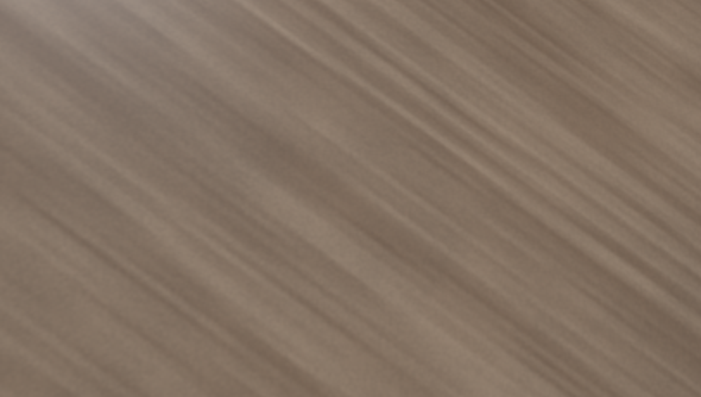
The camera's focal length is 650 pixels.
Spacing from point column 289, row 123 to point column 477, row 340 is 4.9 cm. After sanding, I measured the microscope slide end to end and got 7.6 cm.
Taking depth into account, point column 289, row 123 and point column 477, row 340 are 4.9 cm apart.
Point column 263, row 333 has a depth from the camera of 10.4 cm.
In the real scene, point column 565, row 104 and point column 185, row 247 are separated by 7.1 cm, point to point.
